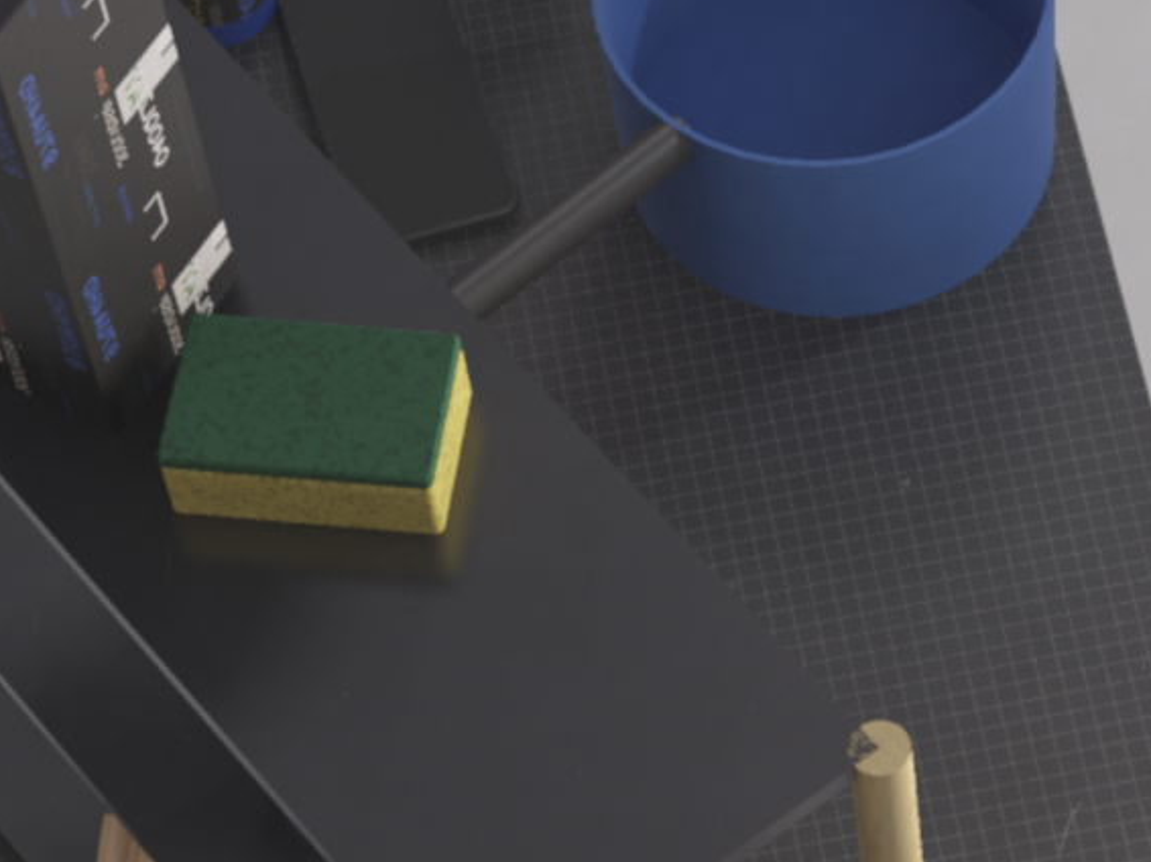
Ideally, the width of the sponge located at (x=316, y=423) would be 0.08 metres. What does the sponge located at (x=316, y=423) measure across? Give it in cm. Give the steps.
Distance: about 164.8 cm
Edge pixels: (306, 520), (322, 324)
Size in pixels = sqrt((322 - 306)^2 + (520 - 324)^2) = 197 px
Focal length: about 5160 px
Real size = distance * size in pixels / focal length = 164.8 * 197 / 5160 = 6.3 cm
